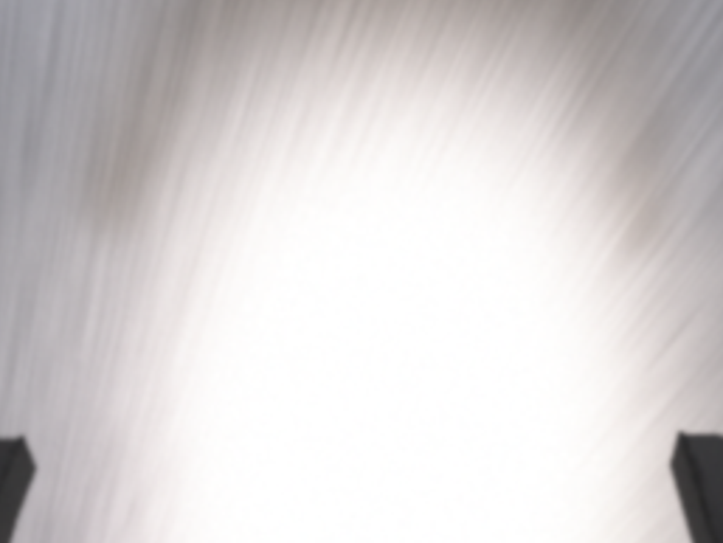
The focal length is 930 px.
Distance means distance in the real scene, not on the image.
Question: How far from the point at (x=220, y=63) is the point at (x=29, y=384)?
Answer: 9cm

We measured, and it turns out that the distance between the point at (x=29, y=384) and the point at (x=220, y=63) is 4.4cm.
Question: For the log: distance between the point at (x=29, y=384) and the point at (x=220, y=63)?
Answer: 4.4cm

